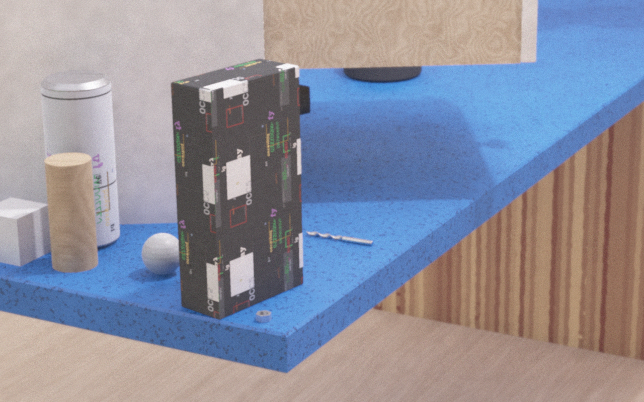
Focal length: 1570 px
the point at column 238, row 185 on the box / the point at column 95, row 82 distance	7 inches.
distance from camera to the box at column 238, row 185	42.3 inches.
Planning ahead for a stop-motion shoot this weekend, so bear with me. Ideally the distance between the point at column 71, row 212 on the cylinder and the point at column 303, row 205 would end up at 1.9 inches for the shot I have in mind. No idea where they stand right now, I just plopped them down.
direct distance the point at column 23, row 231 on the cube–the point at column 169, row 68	6.8 inches.
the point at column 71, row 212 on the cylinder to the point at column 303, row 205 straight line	9 inches.
